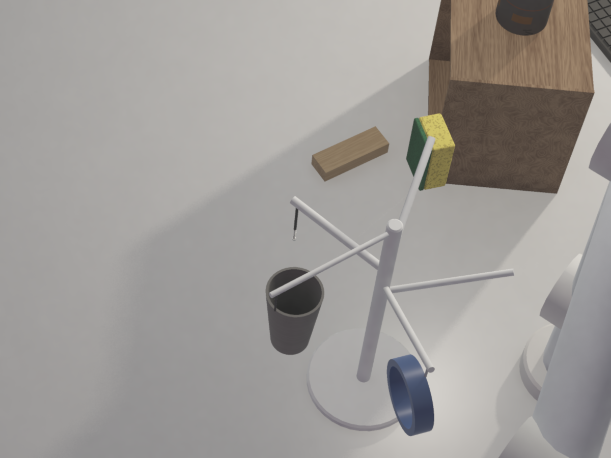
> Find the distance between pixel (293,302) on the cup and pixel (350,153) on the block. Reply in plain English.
About 0.5 meters, straight-line.
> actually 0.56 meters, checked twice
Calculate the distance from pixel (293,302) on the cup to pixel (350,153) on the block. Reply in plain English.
I get 0.56 meters.
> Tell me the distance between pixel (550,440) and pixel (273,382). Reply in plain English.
I get 0.67 meters.
